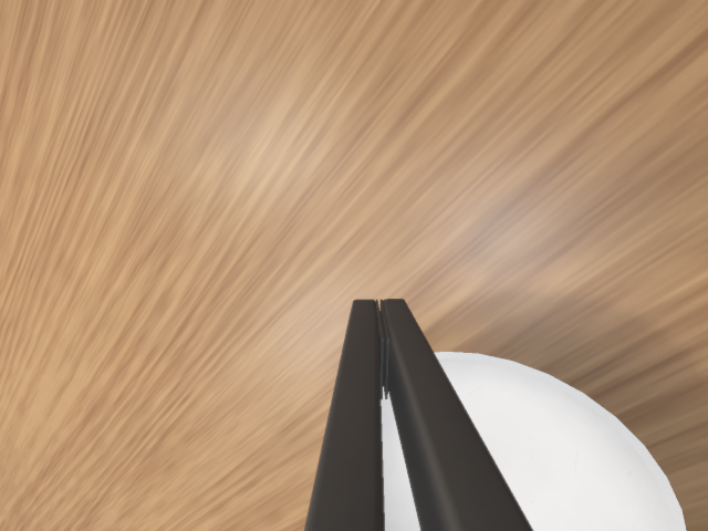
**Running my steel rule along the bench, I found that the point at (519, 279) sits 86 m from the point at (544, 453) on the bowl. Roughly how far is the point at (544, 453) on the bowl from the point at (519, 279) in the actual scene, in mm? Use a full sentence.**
I think there's been a mix-up: it looks like 86 millimetres, not 86 m.

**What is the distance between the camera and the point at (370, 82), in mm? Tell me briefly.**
169 millimetres, roughly.

